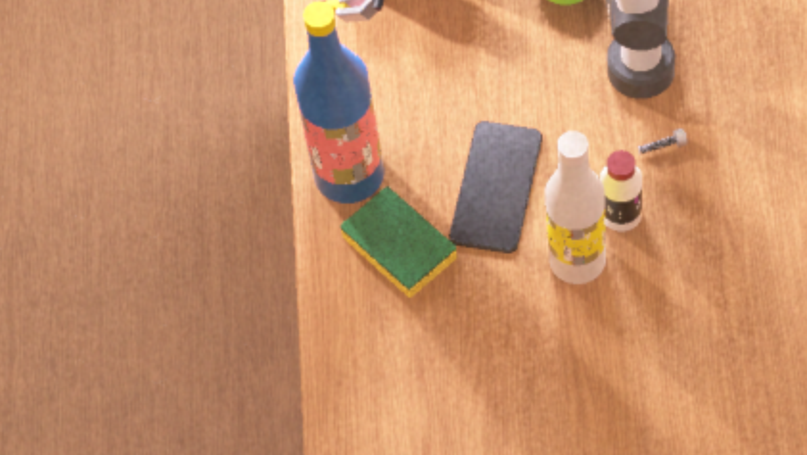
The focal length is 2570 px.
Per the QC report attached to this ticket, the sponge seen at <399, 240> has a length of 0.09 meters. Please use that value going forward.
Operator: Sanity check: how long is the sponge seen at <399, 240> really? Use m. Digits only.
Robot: 0.09
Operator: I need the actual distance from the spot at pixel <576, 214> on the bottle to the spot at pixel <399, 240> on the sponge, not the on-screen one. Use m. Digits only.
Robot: 0.18
